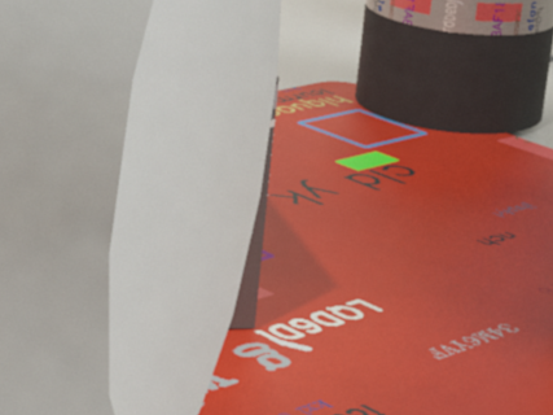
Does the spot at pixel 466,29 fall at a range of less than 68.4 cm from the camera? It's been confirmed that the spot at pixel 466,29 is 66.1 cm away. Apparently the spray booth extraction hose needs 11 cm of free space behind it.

Yes.

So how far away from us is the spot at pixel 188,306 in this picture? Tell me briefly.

That's 26.3 cm.

